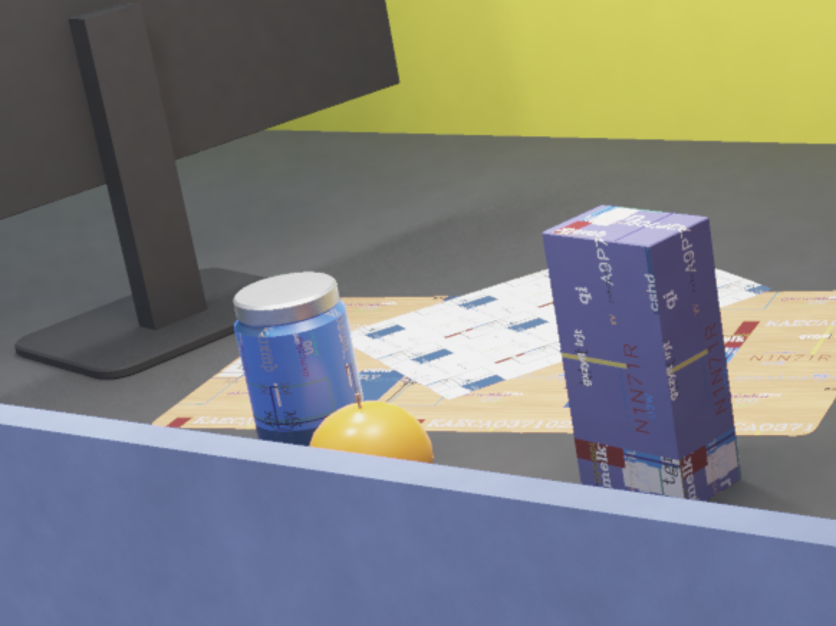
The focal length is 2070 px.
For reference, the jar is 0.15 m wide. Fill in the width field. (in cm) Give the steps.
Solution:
Actual span ≈ 15.0 cm (given)
There's nothing to calculate: the width is 15.0 cm.
